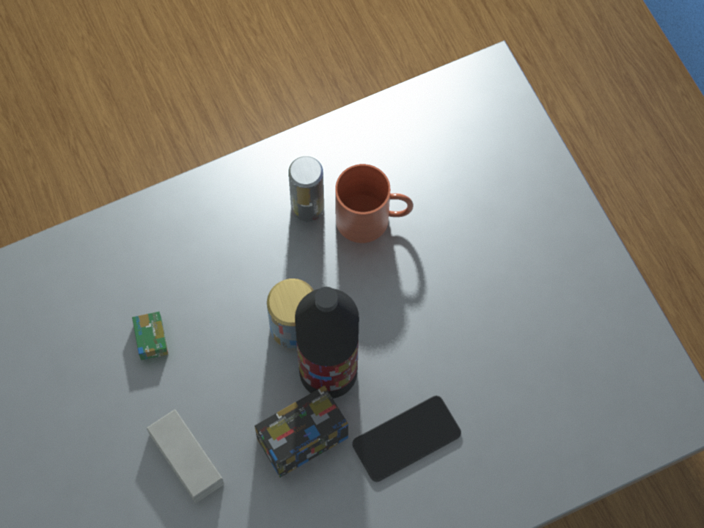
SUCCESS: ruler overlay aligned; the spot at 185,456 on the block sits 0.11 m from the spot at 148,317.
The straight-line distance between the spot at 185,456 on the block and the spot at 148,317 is 0.11 m.
